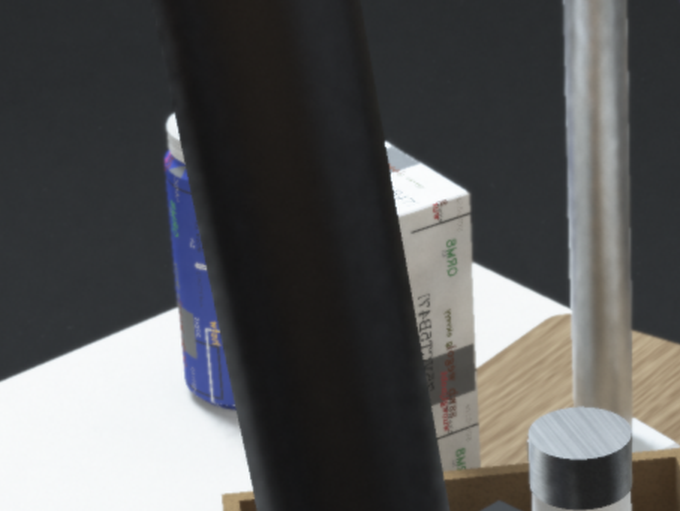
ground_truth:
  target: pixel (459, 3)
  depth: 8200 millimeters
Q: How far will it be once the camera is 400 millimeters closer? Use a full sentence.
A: Going by the figure you gave, it's 7800 millimeters.
